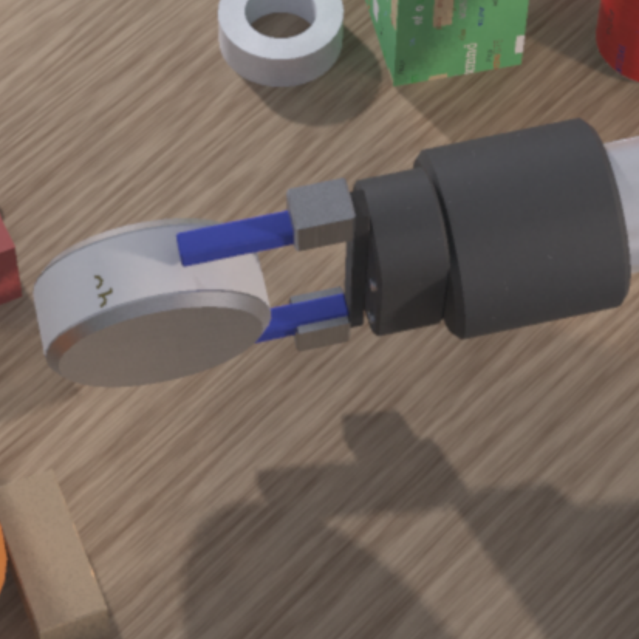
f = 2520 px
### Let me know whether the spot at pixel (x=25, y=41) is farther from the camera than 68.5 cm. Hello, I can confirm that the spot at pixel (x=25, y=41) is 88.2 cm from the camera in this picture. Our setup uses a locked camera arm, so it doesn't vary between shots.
yep

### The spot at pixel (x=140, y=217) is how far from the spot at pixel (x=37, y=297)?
11.3 cm

